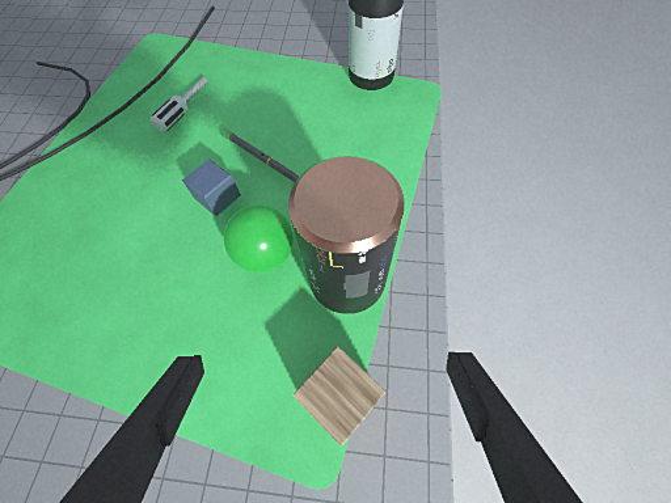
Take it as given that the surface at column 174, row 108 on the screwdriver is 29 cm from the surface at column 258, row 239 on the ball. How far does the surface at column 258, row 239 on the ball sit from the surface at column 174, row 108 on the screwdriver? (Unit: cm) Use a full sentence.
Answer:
Going straight from the surface at column 174, row 108 on the screwdriver to the surface at column 258, row 239 on the ball covers 29 cm.
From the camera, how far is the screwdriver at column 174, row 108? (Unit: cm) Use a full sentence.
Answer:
The camera is separated from the screwdriver at column 174, row 108 by 49.9 cm.
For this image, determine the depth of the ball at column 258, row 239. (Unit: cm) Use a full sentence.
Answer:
The distance between the lens and the ball at column 258, row 239 is 34.5 cm.
